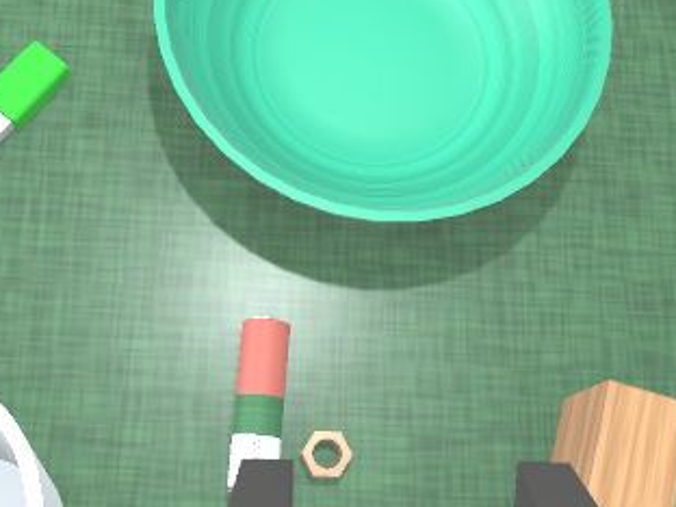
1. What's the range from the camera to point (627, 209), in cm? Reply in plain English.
31.6 centimeters or so.
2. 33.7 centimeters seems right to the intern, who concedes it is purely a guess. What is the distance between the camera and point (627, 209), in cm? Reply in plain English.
31.6 centimeters from the camera.
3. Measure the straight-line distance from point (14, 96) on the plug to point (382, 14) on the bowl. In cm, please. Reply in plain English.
Estimated: 12.2 centimeters.
